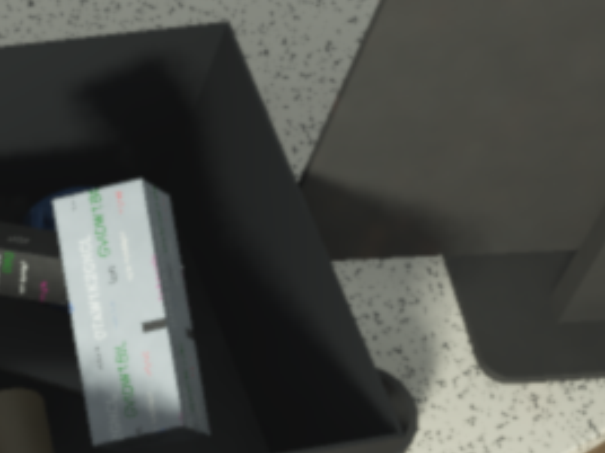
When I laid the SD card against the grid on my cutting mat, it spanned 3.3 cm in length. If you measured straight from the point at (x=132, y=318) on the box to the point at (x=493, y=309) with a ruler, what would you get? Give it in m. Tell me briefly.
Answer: That's roughly 0.45 m.
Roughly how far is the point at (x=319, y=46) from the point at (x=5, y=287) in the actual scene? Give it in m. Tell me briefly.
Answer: That's roughly 0.5 m.
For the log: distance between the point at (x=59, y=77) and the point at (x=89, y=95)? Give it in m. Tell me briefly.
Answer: Roughly 0.04 m.
